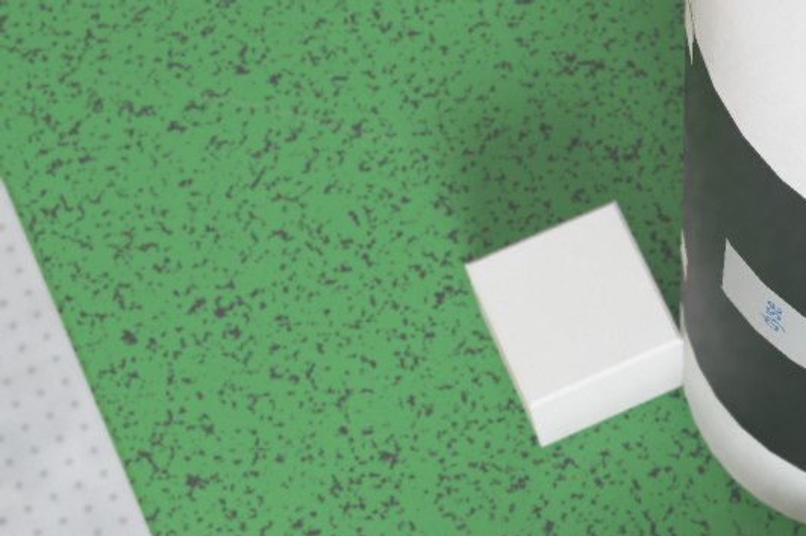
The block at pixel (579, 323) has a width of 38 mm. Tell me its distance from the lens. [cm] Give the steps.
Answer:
Actual size ~ 3.8 cm (your figure)
Edges: (502, 356), (656, 287)
Apparent size = sqrt((656 - 502)**2 + (356 - 287)**2) = 169 px
Focal length ~ 1670 px
Depth = focal length * actual size / apparent size = 1670 * 3.8 / 169 = 37.6 cm
